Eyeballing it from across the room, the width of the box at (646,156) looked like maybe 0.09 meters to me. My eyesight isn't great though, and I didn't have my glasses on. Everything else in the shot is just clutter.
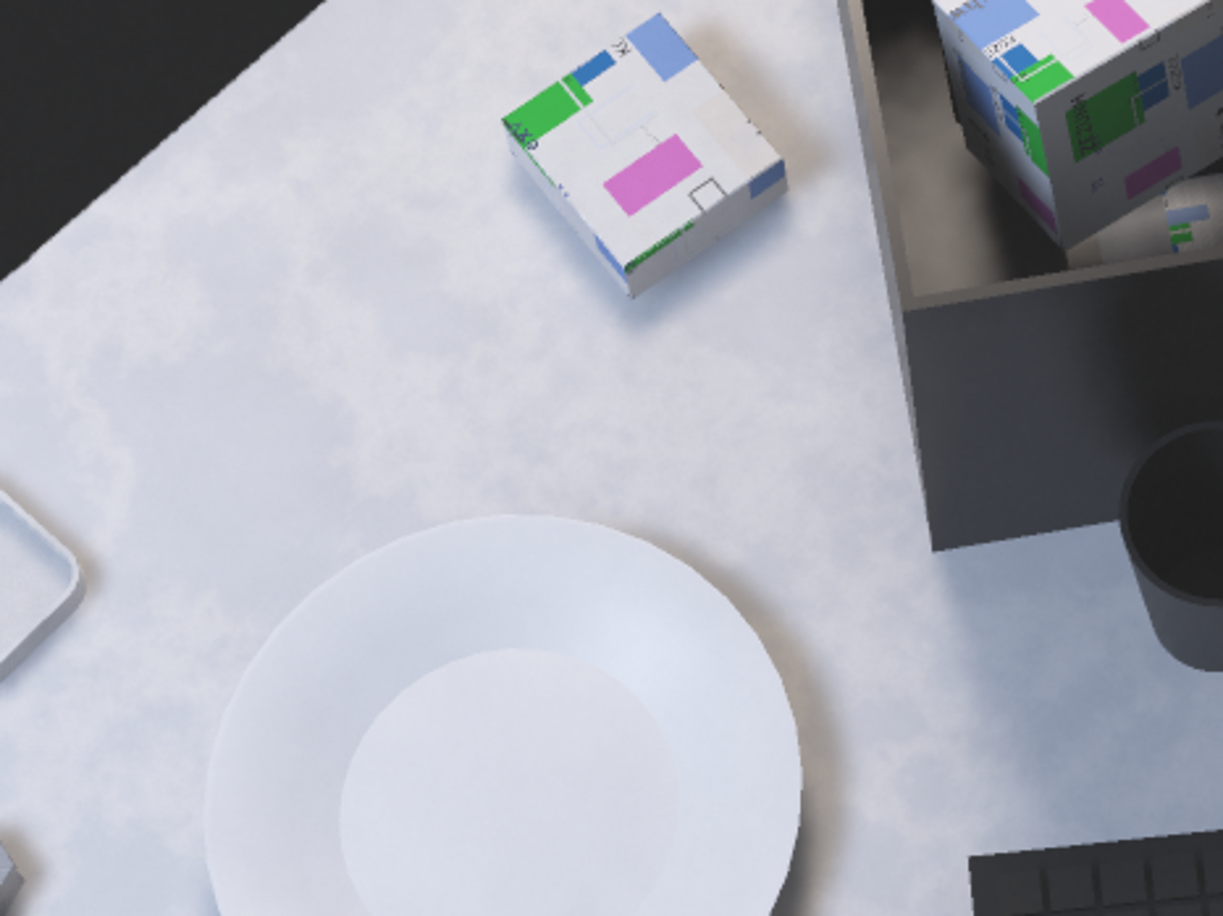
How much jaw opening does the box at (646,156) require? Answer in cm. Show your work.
Distance ≈ 179.5 cm
Edges: (567, 217), (726, 89)
Size in pixels = √((726 - 567)² + (217 - 89)²) = 204 px
Focal length ≈ 4580 px
Real size = distance × size in pixels / focal length = 179.5 × 204 / 4580 = 8.0 cm
